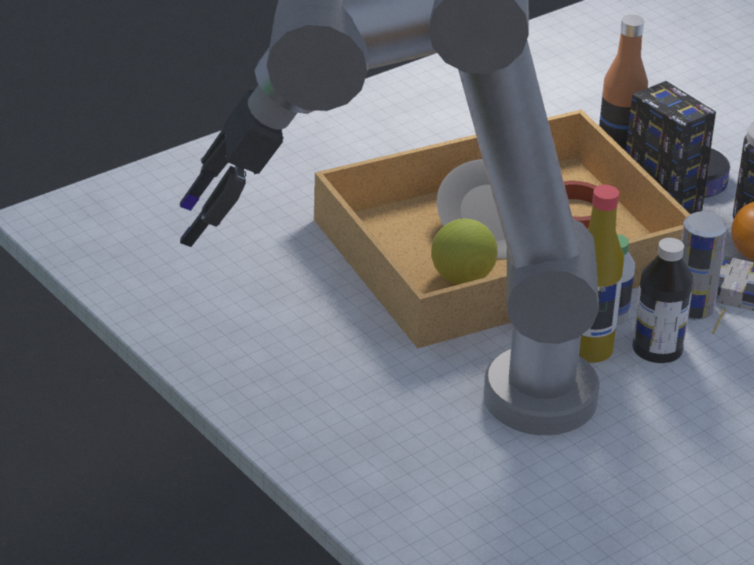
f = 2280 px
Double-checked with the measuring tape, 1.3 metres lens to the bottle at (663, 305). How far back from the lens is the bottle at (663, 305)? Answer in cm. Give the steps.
Depth: about 130.0 cm (as stated)
No estimate is needed, so the answer is 130.0 cm.
